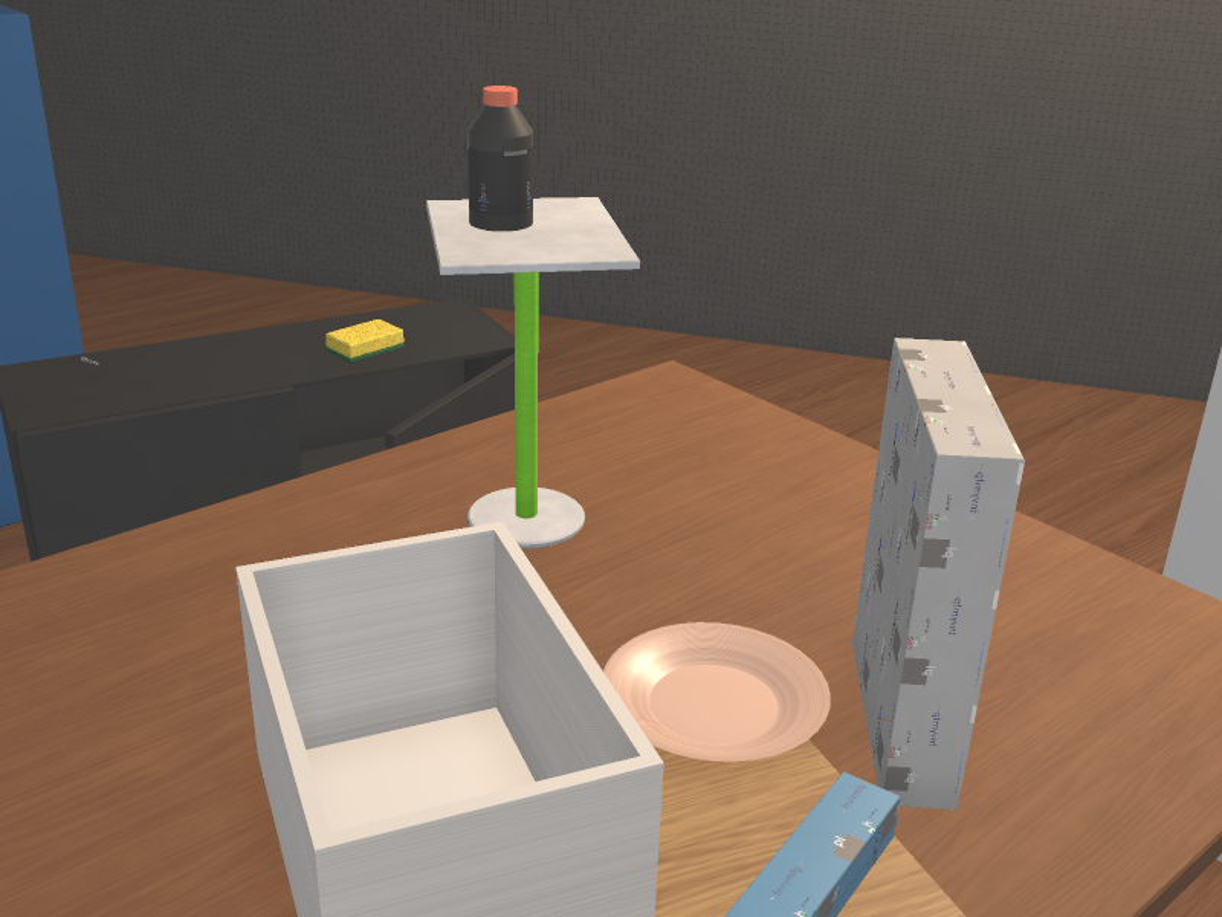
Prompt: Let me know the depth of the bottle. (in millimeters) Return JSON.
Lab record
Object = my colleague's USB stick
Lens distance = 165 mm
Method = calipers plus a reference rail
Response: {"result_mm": 1156}

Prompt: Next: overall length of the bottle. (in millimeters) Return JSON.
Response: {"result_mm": 129}

